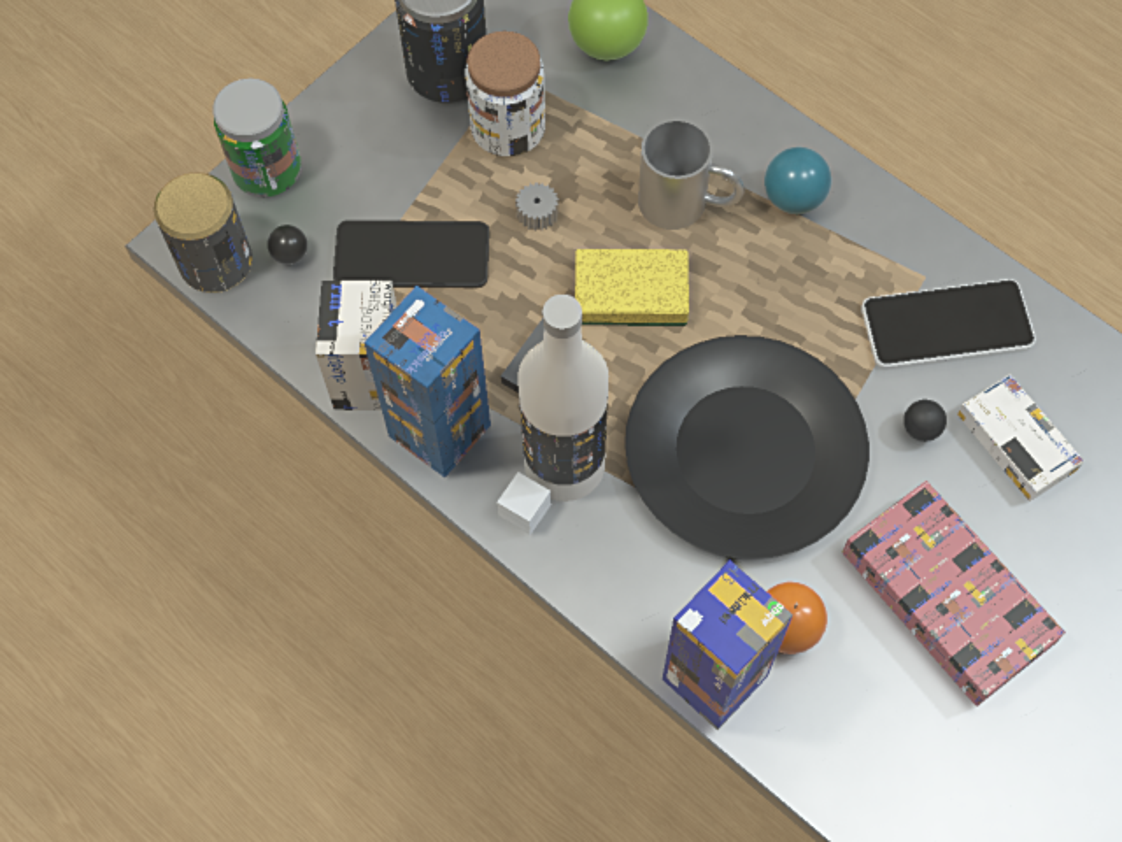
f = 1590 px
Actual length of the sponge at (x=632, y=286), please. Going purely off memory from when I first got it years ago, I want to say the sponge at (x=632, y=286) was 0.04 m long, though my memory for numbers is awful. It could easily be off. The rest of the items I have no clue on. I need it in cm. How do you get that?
Distance from the camera: about 154.1 cm
Edges: (575, 287), (688, 287)
Size in the image = 688 - 575 = 113 px
Actual size = distance from the camera * size in the image / focal length = 154.1 * 113 / 1590 = 11.0 cm
